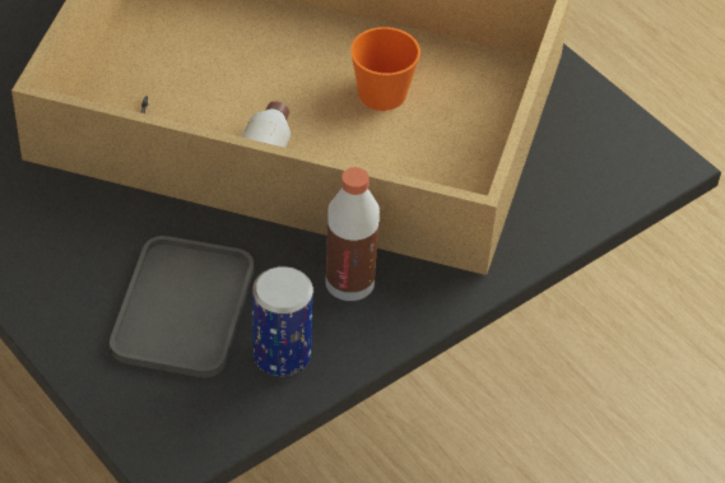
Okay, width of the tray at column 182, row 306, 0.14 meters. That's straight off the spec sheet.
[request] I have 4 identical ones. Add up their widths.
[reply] 0.56 meters
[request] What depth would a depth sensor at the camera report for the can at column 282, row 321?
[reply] ~2.01 meters
